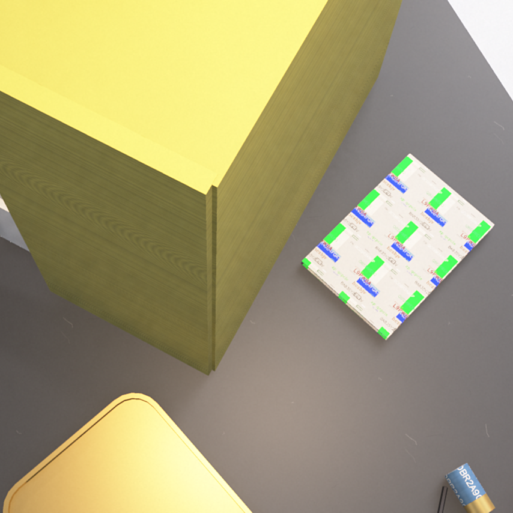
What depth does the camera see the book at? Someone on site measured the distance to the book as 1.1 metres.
1.1 metres

